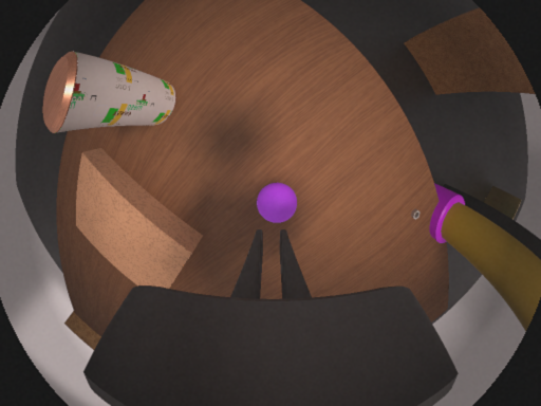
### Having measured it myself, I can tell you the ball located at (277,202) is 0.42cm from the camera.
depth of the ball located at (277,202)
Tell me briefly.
I think there's been a mix-up: it looks like 15.7cm, not 0.42cm.

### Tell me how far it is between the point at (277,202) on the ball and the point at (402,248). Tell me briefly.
Approximately 22.8cm.

